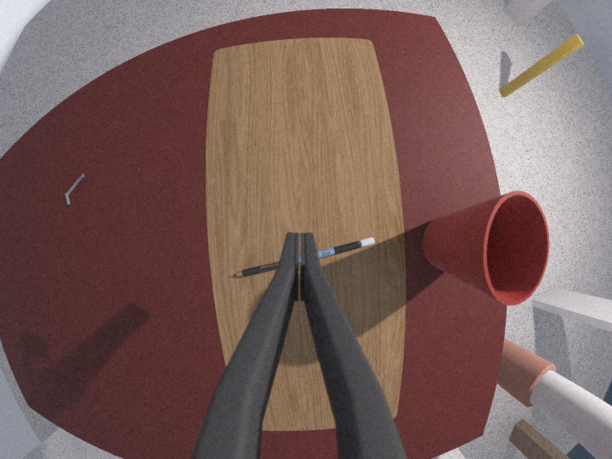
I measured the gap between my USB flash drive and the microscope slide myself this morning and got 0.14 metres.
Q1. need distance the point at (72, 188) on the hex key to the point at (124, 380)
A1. Approximately 0.285 metres.

